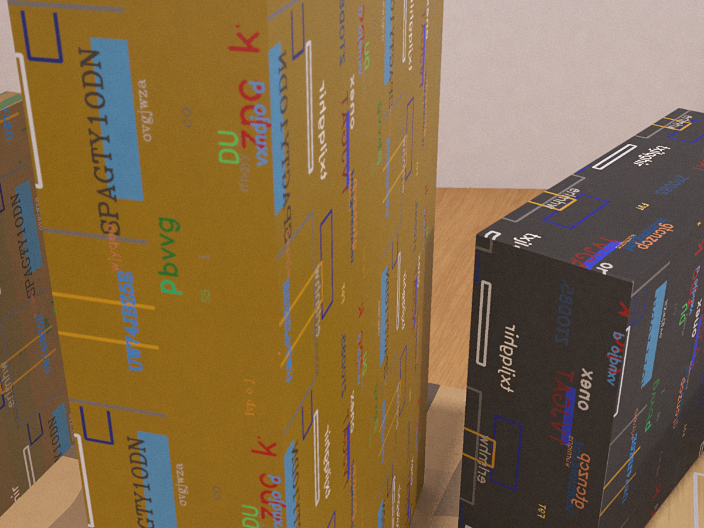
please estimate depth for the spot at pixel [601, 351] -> 14 in.
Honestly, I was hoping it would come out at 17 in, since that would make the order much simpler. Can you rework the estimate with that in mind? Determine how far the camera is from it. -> 14 in.
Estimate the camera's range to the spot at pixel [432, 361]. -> 79.9 in.
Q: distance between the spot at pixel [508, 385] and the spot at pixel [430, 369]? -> 64 in.
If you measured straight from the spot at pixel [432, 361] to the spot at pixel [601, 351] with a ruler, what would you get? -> 66.3 in.
